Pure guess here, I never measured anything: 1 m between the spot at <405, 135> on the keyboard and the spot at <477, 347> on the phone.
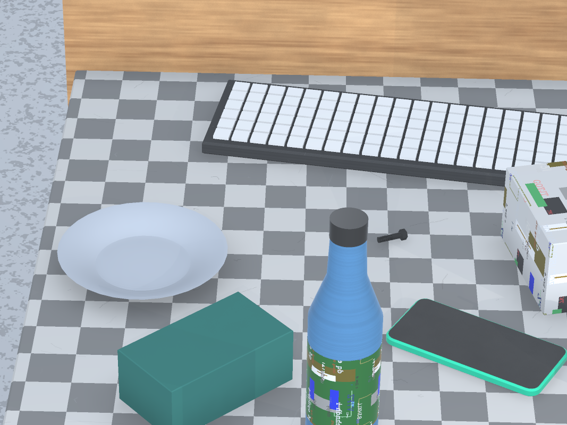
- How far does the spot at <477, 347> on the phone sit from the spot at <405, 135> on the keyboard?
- Approx. 0.3 m.
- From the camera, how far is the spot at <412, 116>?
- Approx. 2.2 m.
